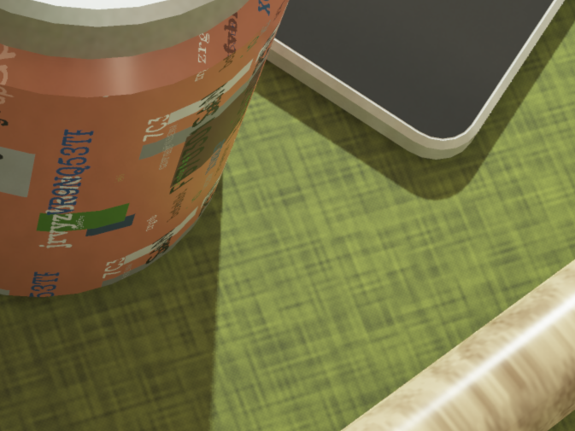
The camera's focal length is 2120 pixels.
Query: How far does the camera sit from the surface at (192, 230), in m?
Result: about 0.446 meters
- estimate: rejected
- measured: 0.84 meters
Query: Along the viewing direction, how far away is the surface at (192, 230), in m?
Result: 0.84 meters
